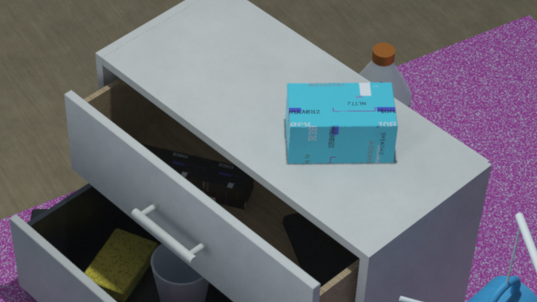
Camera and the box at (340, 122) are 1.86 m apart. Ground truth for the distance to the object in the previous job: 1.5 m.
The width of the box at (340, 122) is 0.14 m.
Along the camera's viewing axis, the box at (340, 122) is 1.86 m out.
